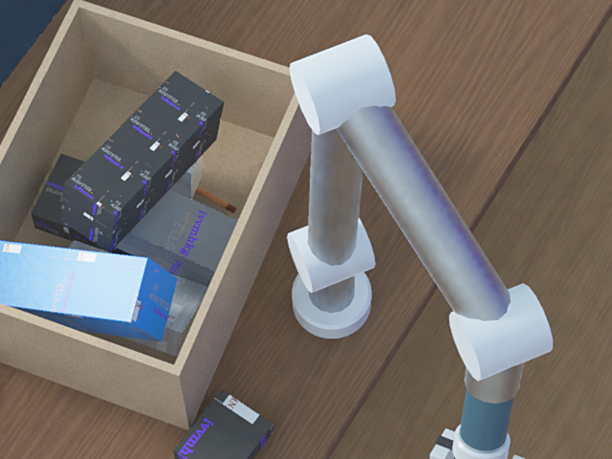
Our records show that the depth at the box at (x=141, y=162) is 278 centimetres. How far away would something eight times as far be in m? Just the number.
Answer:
22.24
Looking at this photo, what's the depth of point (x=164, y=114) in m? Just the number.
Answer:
2.83
